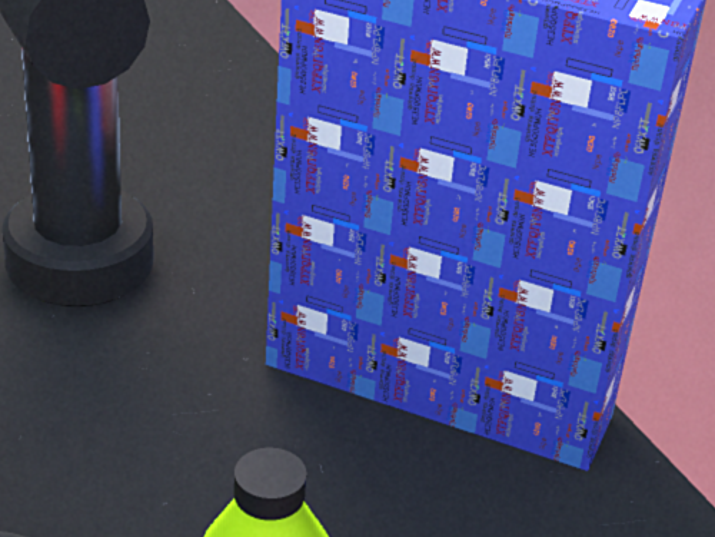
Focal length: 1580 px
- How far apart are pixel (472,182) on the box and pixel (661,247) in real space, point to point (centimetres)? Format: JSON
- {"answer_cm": 189.2}
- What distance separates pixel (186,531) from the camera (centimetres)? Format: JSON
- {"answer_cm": 83}
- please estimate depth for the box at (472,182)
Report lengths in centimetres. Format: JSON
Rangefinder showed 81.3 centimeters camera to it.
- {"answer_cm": 81.3}
